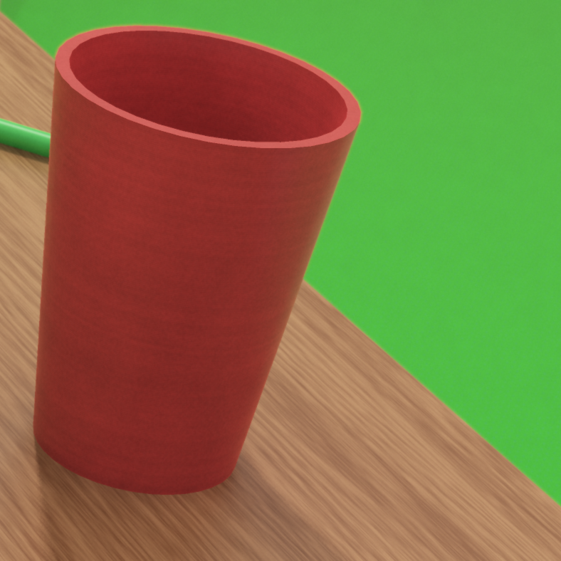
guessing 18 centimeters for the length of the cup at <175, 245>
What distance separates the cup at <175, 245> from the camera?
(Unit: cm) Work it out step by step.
Real span ≈ 10.2 cm
Endpoints: (183, 493), (211, 32)
Span in the image = √((211 - 183)² + (493 - 32)²) = 462 px
Focal length ≈ 2980 px
Distance from the camera = focal length · real span / span in the image = 2980 · 10.2 / 462 = 65.8 cm
